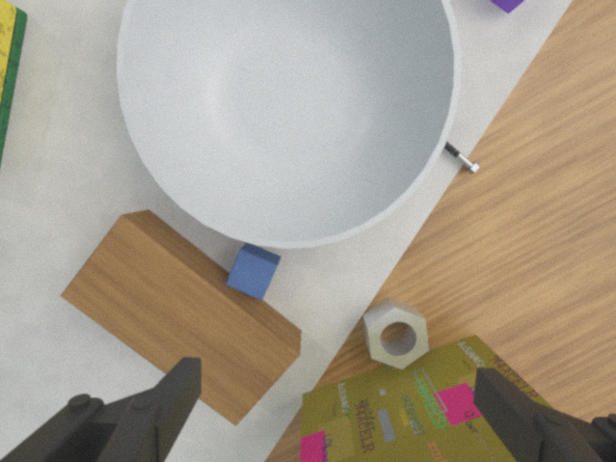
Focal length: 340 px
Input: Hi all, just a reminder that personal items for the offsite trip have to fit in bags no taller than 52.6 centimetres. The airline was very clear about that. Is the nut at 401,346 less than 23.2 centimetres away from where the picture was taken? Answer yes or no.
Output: yes
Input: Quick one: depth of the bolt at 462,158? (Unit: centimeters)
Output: 18.4
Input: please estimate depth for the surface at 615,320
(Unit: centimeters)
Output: 20.3
